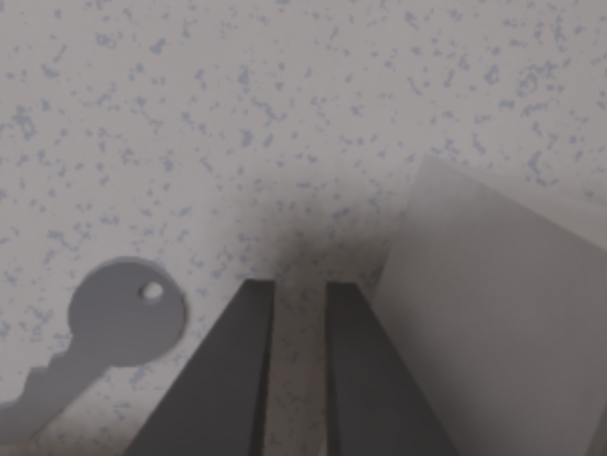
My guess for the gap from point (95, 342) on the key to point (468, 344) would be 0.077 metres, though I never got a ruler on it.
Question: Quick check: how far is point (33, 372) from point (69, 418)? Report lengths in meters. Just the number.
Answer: 0.012

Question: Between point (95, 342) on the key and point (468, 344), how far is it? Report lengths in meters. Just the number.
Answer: 0.062

